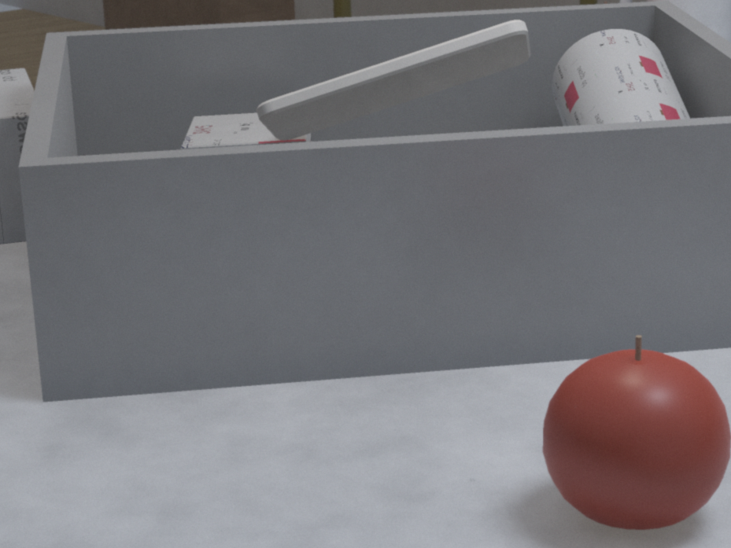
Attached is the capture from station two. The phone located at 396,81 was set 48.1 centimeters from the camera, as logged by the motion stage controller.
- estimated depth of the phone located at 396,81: 48.1 centimeters
